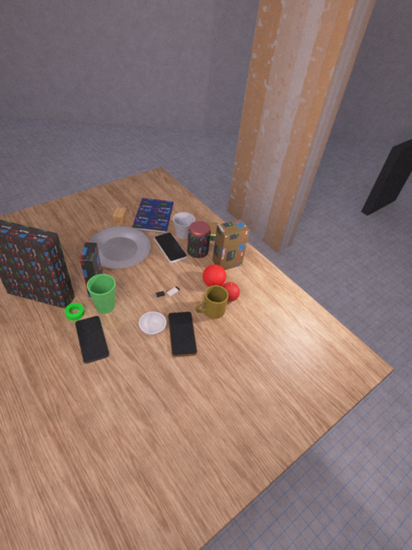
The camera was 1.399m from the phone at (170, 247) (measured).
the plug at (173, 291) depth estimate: 1.245m.
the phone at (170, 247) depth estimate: 1.399m.
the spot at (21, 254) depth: 1.029m.
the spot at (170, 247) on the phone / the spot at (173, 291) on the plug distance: 0.224m.
